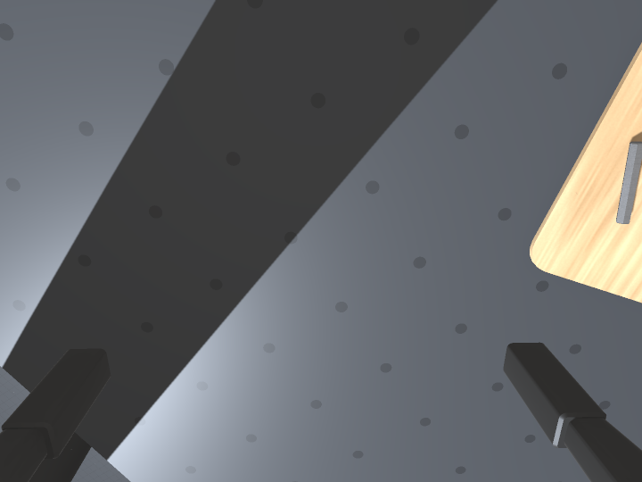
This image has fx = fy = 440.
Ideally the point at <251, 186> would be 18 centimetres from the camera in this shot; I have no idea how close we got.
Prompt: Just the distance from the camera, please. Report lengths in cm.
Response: 19.4 centimetres.

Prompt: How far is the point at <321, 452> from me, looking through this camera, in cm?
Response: 25.3 centimetres.

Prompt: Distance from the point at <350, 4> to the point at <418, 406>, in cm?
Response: 19.8 centimetres.

